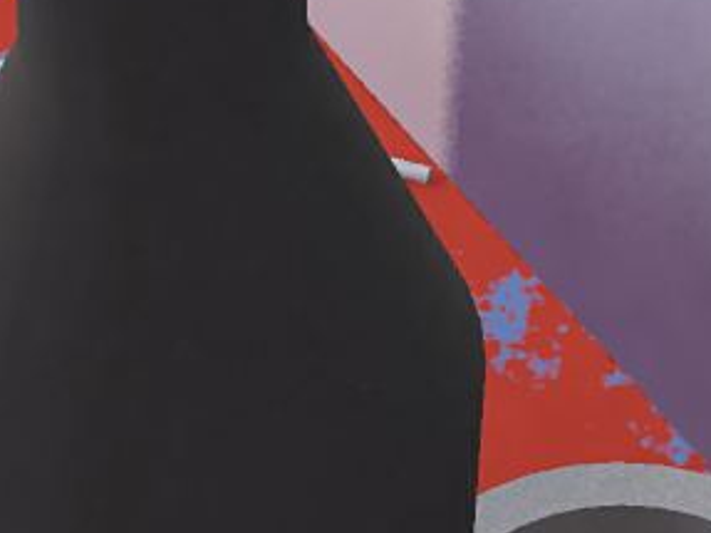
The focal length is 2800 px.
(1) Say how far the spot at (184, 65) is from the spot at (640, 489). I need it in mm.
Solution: approximately 237 mm
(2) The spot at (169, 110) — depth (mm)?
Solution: approximately 295 mm
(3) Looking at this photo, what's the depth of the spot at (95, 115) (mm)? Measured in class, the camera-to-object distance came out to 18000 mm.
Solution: Roughly 297 mm. The 18000 mm figure must have the wrong number or unit.
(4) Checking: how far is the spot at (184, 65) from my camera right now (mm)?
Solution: approximately 291 mm
